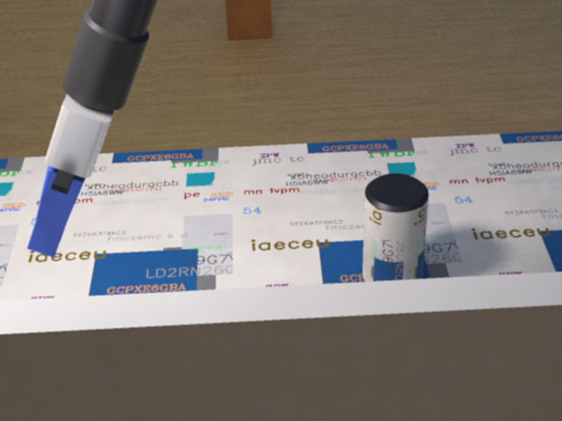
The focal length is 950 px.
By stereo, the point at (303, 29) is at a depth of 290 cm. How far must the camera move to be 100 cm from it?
190 cm.
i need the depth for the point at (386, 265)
Around 99.5 cm.
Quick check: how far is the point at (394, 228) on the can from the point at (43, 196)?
Around 38.2 cm.
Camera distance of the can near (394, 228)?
Around 96.3 cm.
